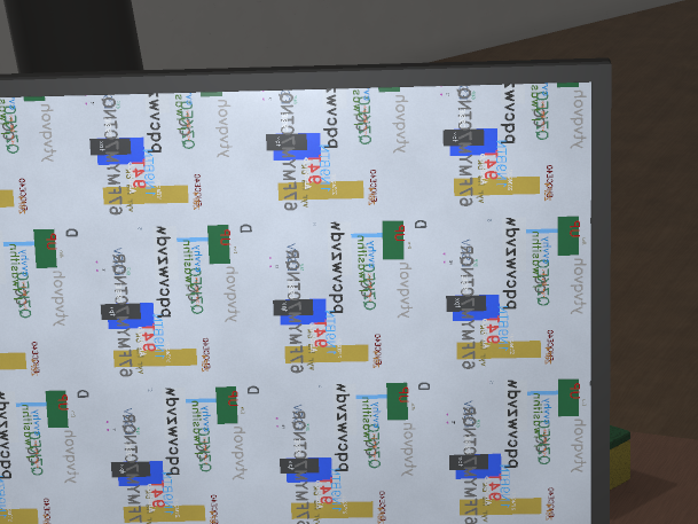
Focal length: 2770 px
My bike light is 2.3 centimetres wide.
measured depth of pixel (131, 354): 129 centimetres
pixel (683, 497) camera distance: 193 centimetres
